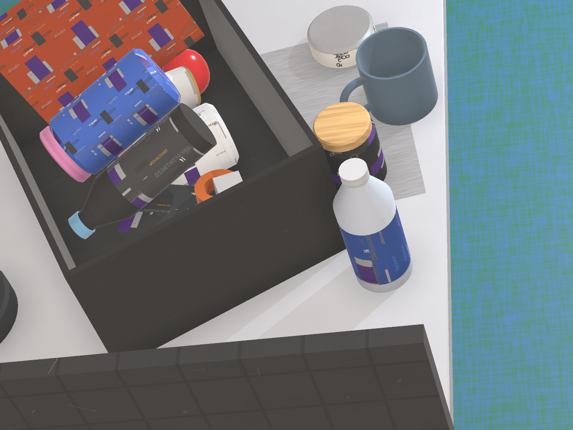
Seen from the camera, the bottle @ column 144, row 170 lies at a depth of 1.7 metres.
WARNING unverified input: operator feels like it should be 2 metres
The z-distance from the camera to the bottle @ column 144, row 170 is 1.7 metres.
